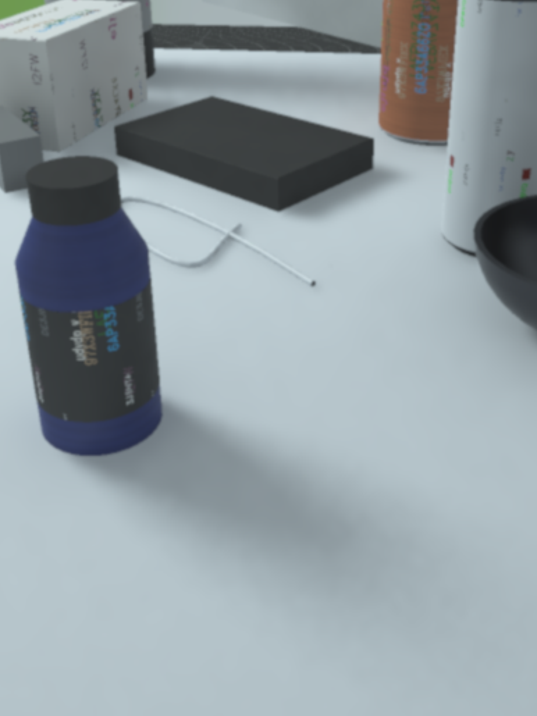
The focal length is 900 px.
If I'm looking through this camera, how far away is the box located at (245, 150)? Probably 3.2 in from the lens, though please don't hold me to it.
20.9 in
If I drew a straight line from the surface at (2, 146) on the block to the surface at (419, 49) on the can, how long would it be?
10.6 in
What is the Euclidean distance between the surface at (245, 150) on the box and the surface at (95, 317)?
10.4 in
